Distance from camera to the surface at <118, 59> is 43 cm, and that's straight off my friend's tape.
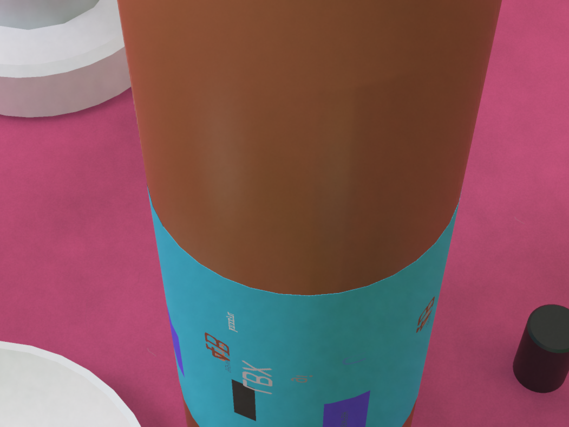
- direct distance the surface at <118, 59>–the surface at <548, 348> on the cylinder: 19.8 cm.
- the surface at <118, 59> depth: 43 cm.
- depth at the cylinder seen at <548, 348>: 34.7 cm.
